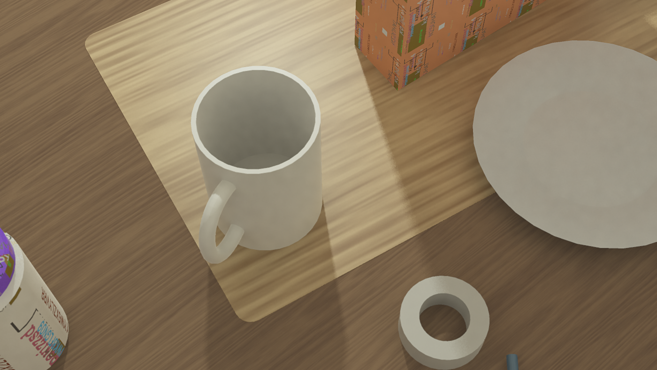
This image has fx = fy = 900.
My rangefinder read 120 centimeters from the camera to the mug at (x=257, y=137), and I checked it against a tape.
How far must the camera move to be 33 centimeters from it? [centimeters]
87 centimeters
